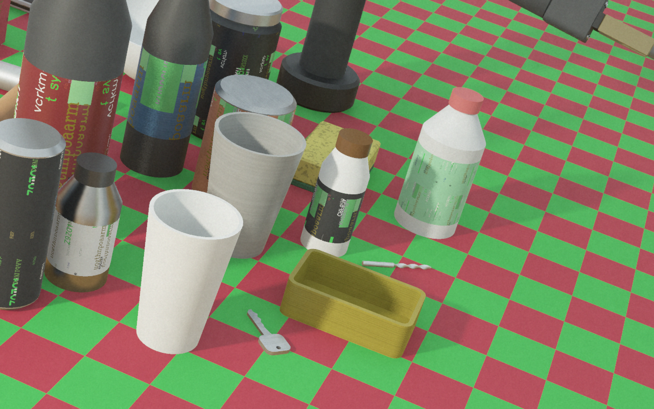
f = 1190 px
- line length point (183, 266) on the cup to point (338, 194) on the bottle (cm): 23
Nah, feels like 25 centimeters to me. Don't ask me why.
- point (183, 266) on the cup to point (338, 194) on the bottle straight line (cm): 23
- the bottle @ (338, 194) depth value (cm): 102
